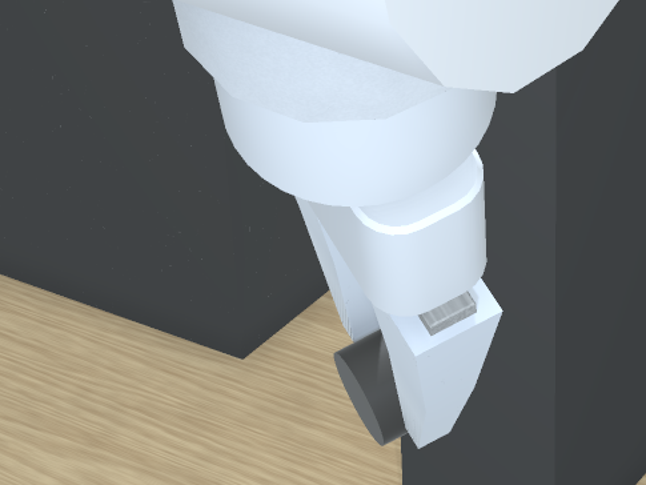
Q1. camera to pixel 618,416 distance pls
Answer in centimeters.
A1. 211.9 cm from the camera.

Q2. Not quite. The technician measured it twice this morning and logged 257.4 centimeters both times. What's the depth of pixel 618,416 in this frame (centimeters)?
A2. It's 257.4 cm away.

